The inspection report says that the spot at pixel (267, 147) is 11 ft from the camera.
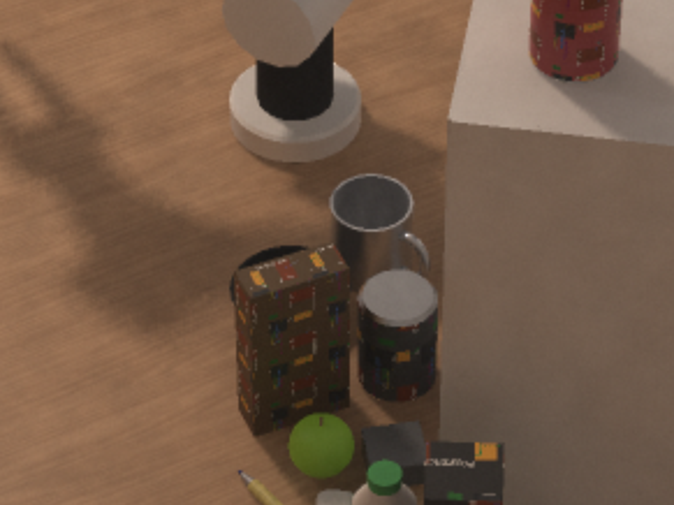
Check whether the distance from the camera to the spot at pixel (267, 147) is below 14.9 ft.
yep
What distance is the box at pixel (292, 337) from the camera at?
around 9.9 ft
